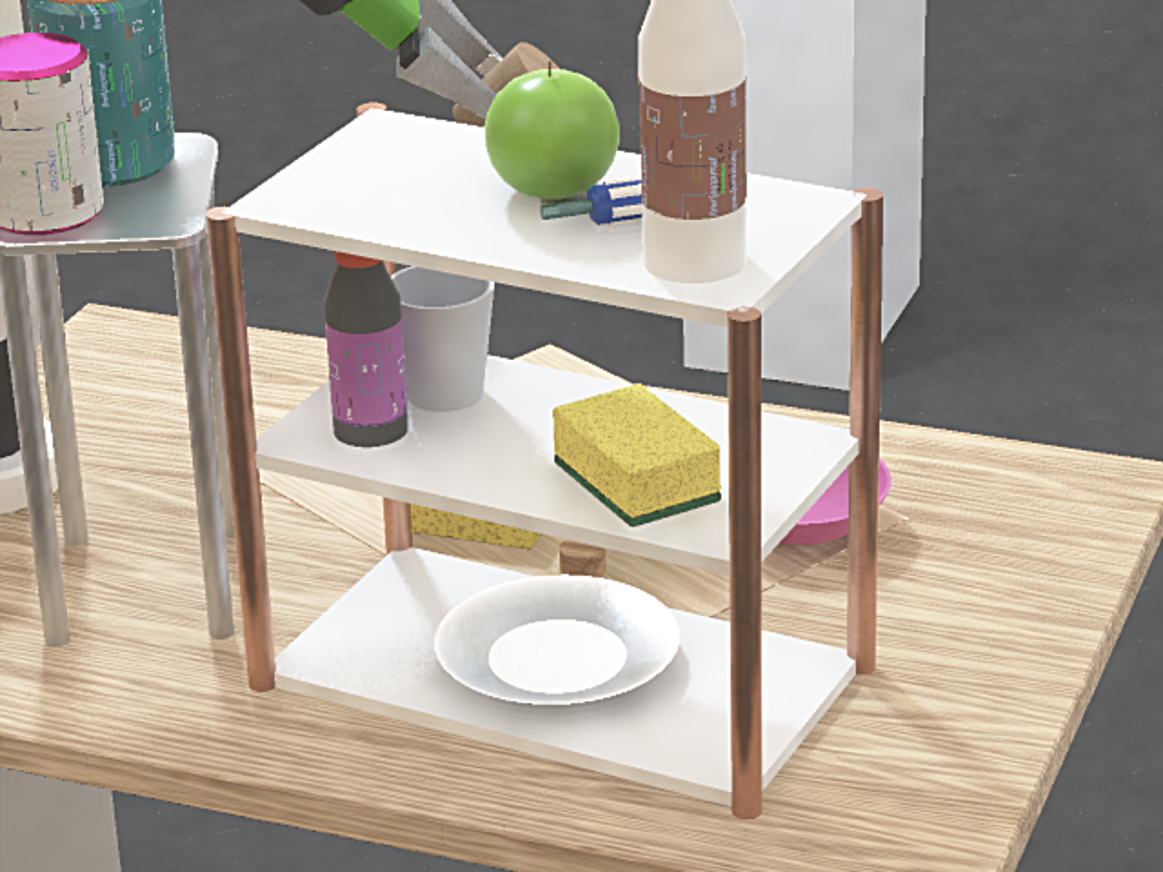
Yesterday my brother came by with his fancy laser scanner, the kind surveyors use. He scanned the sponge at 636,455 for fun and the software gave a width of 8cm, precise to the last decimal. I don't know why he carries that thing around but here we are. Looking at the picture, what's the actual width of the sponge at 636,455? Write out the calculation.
True size = 8.0 cm (given)
So the width is 8.0 cm.
